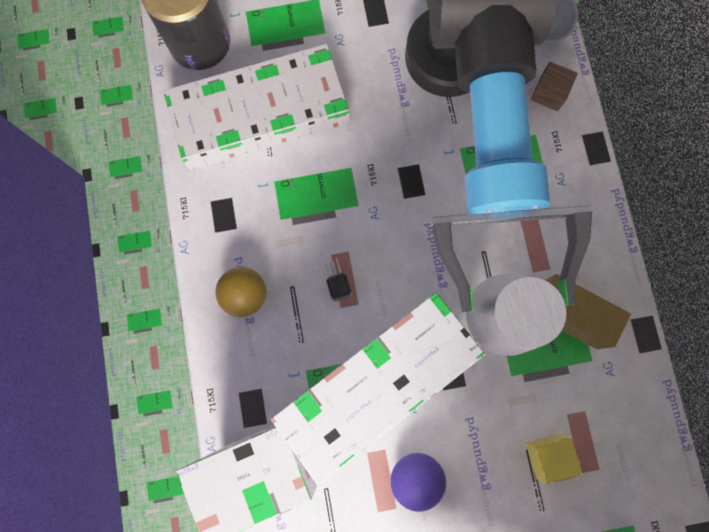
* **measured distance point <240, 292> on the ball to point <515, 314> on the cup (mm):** 318
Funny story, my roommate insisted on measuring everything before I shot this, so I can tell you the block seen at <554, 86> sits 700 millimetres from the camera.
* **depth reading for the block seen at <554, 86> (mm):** 700
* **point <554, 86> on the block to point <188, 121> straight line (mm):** 412
